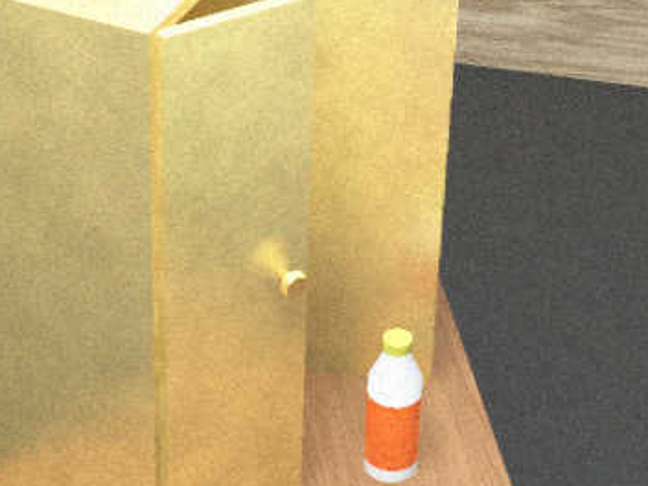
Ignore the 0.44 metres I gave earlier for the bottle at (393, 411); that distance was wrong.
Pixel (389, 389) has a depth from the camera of 2.46 metres.
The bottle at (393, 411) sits 2.47 metres from the camera.
